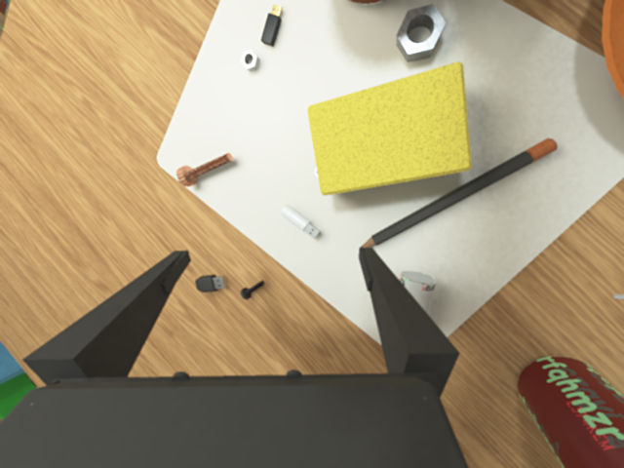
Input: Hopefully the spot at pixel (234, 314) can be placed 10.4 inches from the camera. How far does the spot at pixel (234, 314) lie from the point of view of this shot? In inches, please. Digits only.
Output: 10.7
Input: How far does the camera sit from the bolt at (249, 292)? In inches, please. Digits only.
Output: 9.9
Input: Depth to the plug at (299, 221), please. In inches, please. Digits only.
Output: 8.6
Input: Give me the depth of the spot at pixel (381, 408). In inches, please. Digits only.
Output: 2.6
